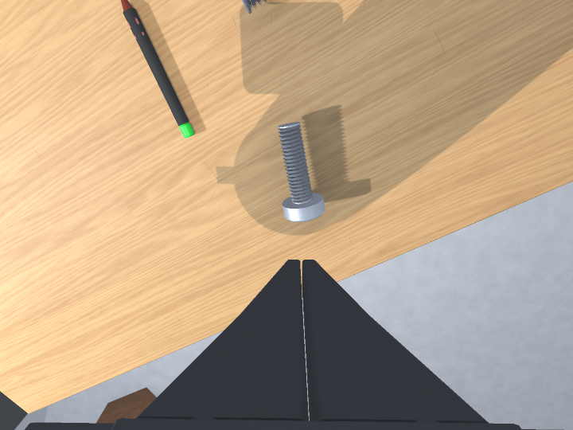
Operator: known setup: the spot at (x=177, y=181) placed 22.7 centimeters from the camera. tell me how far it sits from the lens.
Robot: 22.7 centimeters
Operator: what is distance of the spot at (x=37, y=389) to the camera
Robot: 31.9 centimeters
